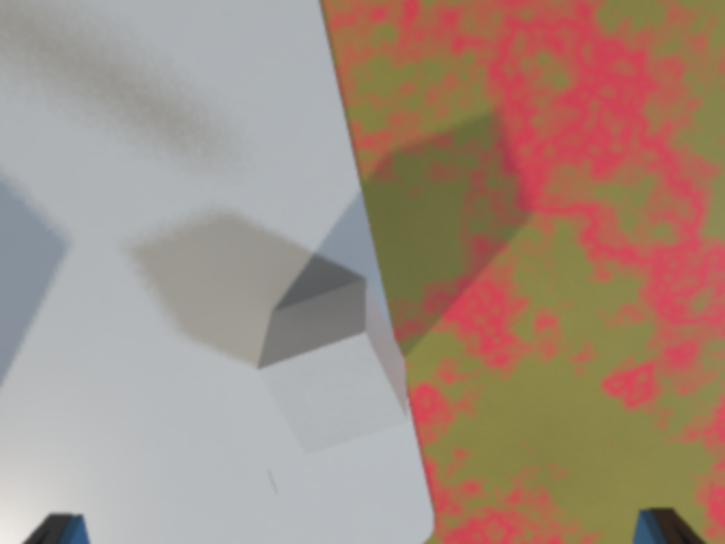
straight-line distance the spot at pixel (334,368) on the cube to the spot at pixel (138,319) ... 2 inches.
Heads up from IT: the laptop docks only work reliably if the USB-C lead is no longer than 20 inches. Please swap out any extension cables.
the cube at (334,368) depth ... 6 inches.
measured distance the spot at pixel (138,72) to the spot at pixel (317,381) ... 3 inches.
